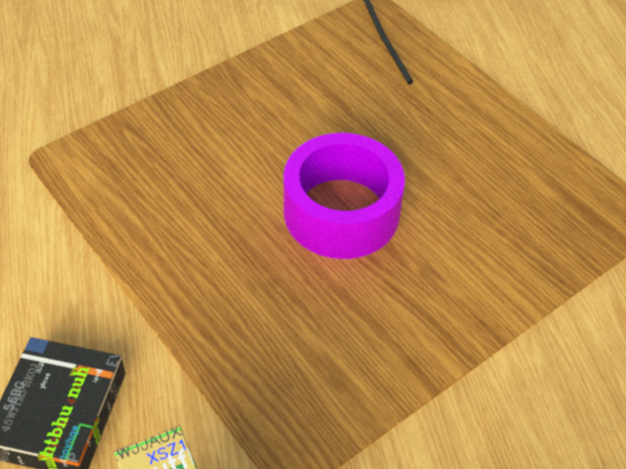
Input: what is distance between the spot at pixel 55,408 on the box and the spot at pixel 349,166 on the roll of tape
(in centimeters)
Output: 32.5
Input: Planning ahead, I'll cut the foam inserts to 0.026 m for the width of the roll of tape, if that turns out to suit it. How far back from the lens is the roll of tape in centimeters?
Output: 83.5
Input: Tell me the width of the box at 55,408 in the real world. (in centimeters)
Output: 7.6
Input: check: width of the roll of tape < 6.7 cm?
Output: No
